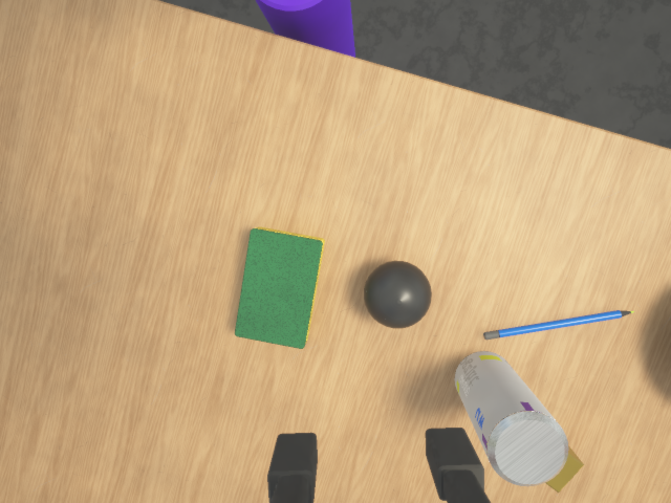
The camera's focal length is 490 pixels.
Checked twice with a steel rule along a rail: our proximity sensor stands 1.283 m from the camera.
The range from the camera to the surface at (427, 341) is 0.455 m.
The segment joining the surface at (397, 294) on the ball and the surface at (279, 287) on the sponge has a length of 0.106 m.
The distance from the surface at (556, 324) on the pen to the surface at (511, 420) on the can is 0.149 m.
